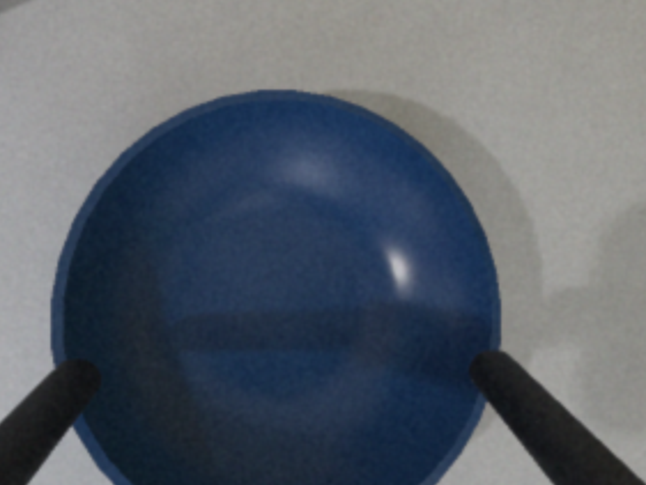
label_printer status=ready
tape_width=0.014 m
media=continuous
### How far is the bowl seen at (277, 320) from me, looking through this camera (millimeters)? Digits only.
173

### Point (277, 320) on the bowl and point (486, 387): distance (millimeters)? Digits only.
69

